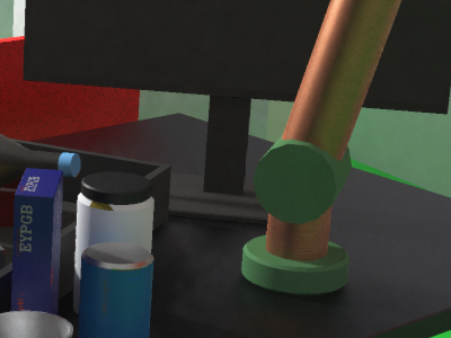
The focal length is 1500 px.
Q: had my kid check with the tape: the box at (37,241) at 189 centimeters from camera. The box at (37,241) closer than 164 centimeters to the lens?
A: no
